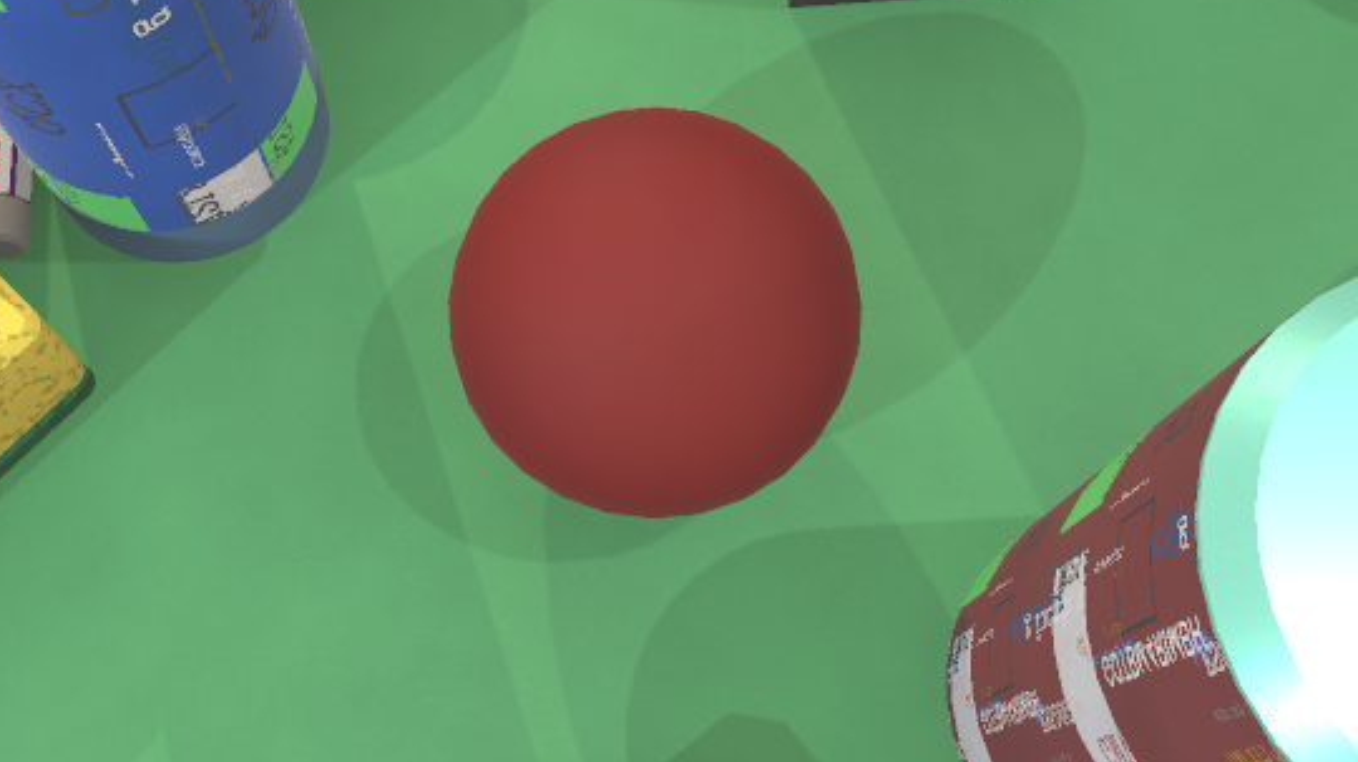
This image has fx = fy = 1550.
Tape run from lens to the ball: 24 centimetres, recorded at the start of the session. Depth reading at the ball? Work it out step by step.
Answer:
Depth = 24.0 cm (your figure)
There's nothing to calculate: the depth is 24.0 cm.
